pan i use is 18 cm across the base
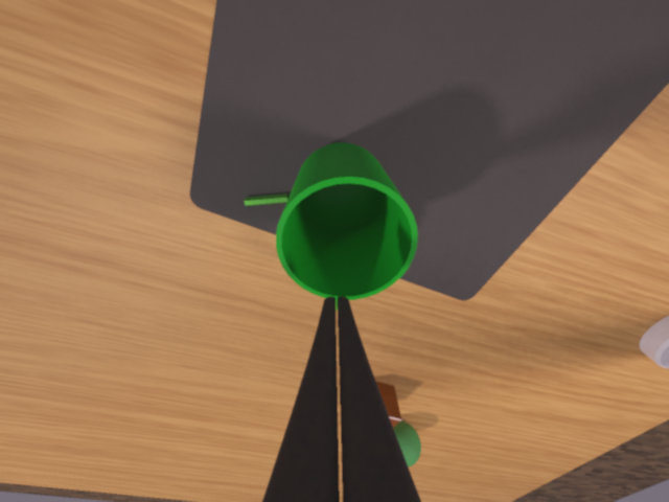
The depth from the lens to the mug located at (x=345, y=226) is 23.1 cm.
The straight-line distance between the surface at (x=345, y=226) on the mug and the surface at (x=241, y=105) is 12 cm.
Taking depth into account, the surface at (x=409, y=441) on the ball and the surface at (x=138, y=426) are 42.1 cm apart.
